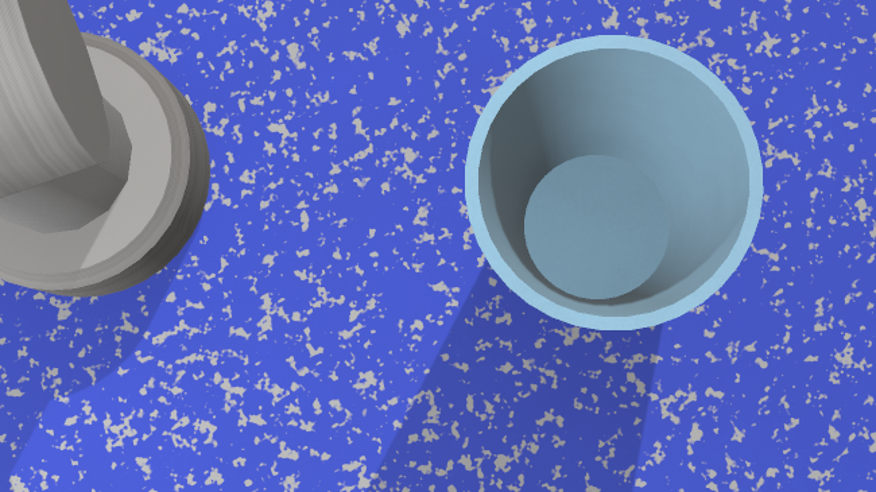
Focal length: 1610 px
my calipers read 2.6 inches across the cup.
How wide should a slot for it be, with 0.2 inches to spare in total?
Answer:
2.8 inches
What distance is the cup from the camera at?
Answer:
17.8 inches
